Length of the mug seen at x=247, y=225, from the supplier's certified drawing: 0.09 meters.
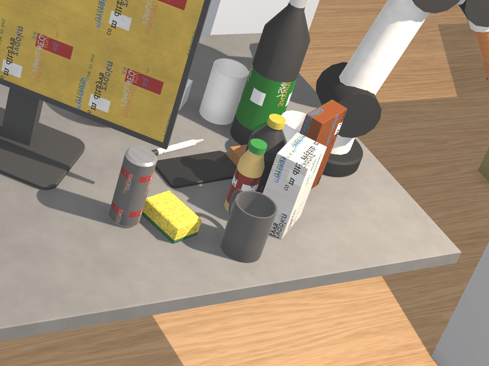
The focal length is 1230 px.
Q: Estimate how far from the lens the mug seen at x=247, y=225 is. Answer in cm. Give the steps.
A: Real span ≈ 9.0 cm, as given
Edges: (235, 260), (258, 192)
Span in pixels = √((258 − 235)² + (260 − 192)²) = 72 px
Distance from the camera = focal length × real span / span in pixels = 1230 × 9.0 / 72 = 153.8 cm
